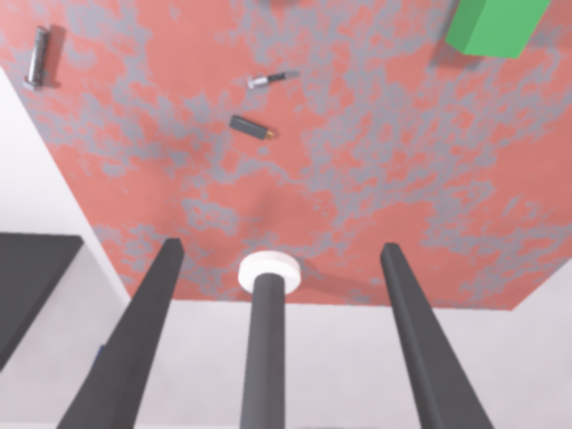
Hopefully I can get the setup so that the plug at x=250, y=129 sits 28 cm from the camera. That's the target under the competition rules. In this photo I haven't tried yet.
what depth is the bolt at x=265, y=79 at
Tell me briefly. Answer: 25.7 cm, roughly.
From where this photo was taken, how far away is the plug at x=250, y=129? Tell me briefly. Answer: The plug at x=250, y=129 sits about 28.9 cm away.
